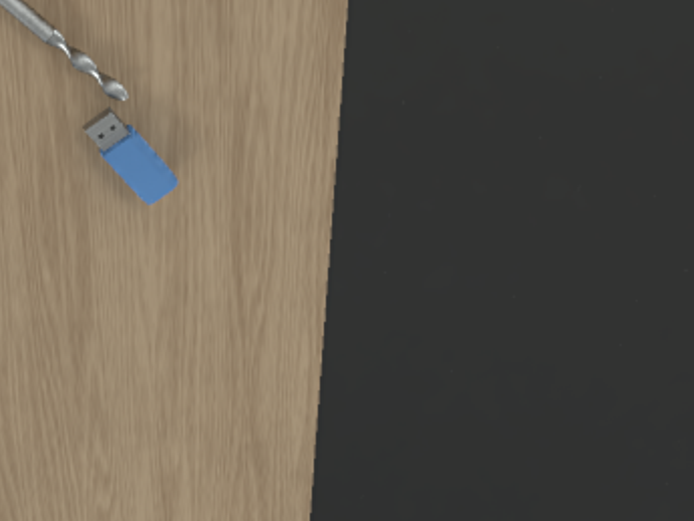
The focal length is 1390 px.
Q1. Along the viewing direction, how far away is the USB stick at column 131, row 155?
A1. 50.3cm

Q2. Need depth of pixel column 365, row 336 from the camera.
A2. 192.8cm

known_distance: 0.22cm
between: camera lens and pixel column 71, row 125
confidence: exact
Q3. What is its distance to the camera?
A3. 0.22cm can't be right. It looks like about 49.8cm.

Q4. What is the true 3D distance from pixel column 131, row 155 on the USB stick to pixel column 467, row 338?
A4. 151.8cm

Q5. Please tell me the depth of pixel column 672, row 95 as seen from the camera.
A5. 184.3cm

